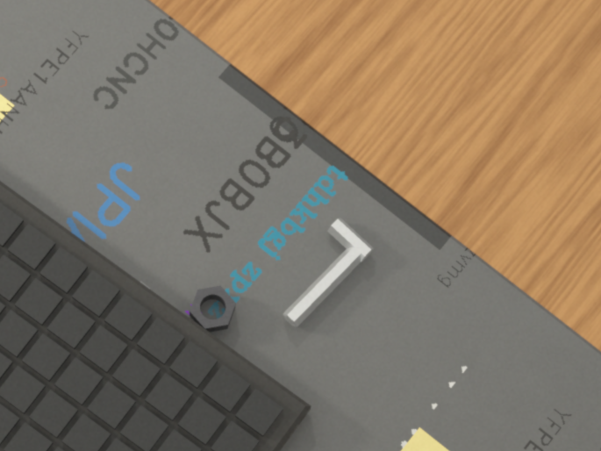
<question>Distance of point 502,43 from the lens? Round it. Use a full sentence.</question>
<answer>The range from the camera to point 502,43 is 2.04 meters.</answer>
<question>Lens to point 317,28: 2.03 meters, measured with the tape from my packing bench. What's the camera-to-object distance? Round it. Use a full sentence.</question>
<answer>The camera sees point 317,28 at a depth of 2.03 meters.</answer>
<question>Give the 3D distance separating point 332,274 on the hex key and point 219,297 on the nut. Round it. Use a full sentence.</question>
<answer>Point 332,274 on the hex key and point 219,297 on the nut are 0.05 meters apart.</answer>
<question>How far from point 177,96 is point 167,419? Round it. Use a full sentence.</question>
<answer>The Euclidean distance from point 167,419 to point 177,96 measures 0.16 meters.</answer>
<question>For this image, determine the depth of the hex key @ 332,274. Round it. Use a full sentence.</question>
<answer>The hex key @ 332,274 is at a depth of 0.98 meters.</answer>
